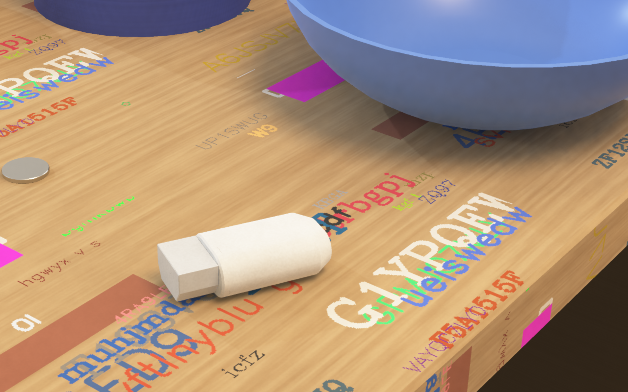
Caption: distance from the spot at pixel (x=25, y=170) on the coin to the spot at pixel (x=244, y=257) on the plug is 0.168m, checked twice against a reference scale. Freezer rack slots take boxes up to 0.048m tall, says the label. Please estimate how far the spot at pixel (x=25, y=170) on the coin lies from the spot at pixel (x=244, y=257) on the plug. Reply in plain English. I'll go with the given 0.168m.
